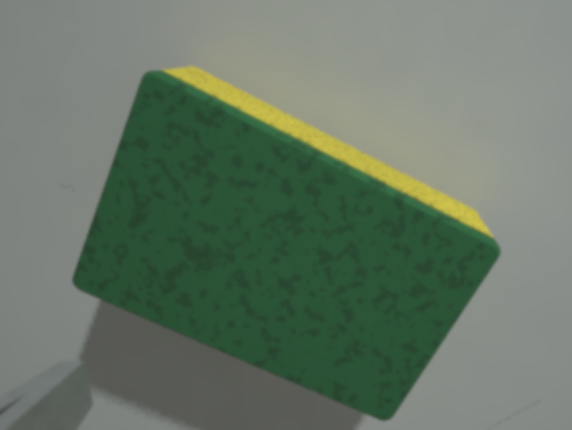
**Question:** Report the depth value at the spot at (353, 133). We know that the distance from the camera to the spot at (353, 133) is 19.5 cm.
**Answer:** That's 19.5 cm.

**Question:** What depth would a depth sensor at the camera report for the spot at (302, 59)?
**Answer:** Depth: 19 cm.

